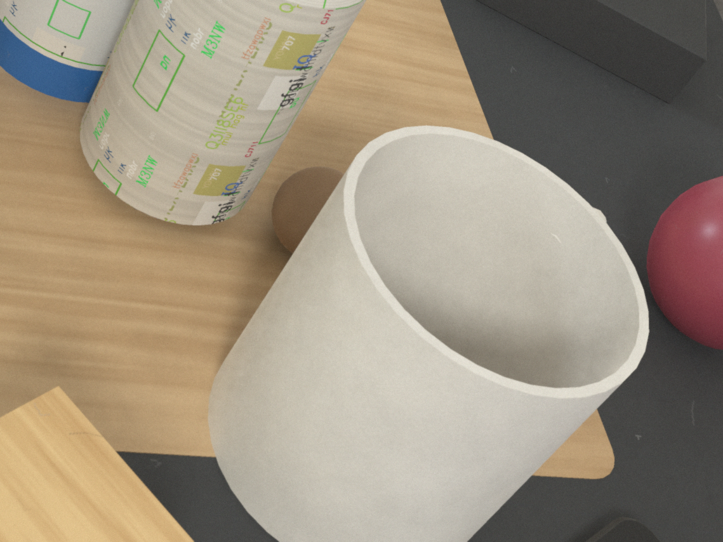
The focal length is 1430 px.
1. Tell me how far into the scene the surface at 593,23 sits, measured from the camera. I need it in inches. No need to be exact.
approximately 25 inches
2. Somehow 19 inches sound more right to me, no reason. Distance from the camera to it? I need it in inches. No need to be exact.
approximately 25 inches
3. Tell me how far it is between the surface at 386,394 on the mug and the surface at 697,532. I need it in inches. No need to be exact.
approximately 7 inches
